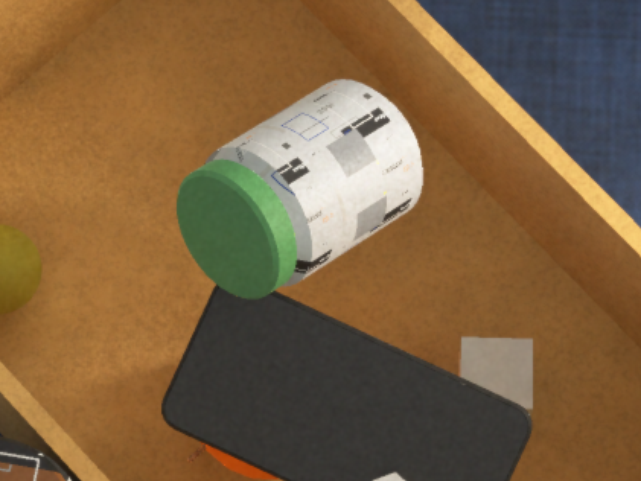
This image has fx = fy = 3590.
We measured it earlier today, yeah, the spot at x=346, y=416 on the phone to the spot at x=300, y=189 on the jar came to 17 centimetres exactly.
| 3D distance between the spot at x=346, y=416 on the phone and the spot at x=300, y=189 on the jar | 17 centimetres |
